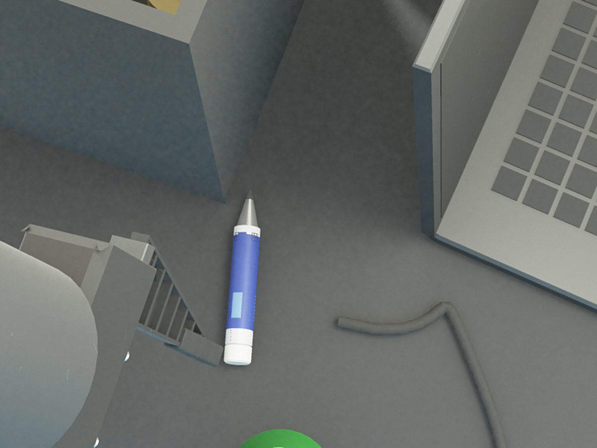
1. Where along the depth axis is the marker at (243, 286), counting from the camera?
Around 61 cm.
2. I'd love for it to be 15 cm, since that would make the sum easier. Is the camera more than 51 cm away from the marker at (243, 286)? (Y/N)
Y
